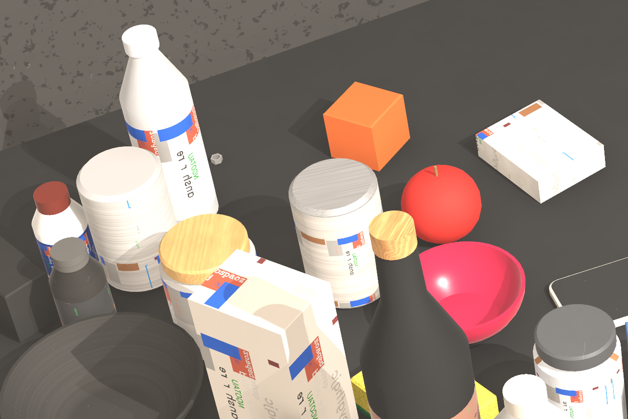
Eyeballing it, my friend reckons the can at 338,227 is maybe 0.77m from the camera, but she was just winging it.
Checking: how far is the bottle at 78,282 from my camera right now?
Roughly 1.71m

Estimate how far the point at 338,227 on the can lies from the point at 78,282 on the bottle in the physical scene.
Roughly 0.22m

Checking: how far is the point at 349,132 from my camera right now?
Roughly 1.87m

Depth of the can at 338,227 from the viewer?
Roughly 1.68m

